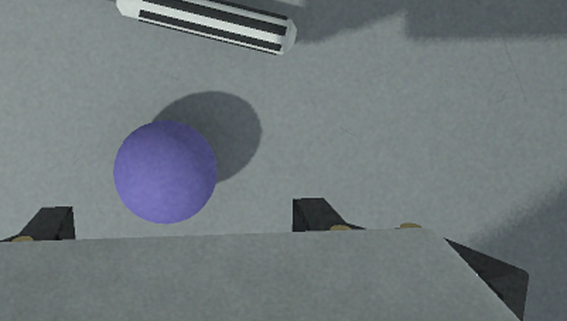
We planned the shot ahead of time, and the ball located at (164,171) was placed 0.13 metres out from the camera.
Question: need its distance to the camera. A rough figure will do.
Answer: 0.13 metres.

